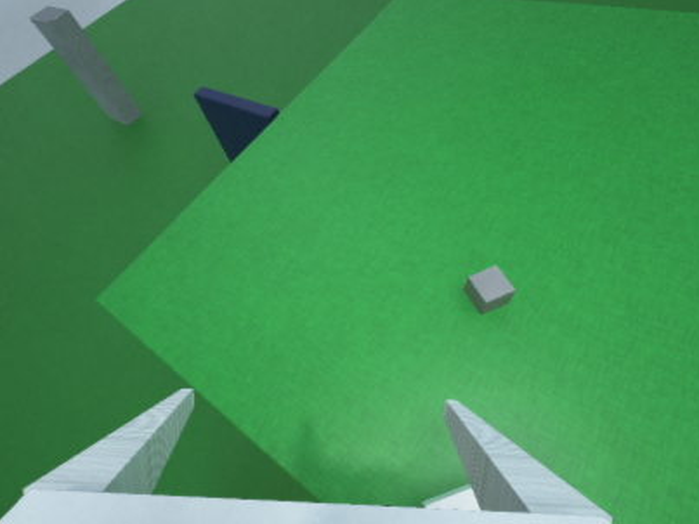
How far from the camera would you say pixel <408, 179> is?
It's roughly 494 mm from the lens.
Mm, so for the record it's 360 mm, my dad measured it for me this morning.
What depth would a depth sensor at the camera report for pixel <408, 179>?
According to the information above, 360 mm.
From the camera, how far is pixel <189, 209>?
The camera is 381 mm from pixel <189, 209>.
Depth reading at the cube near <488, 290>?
265 mm.
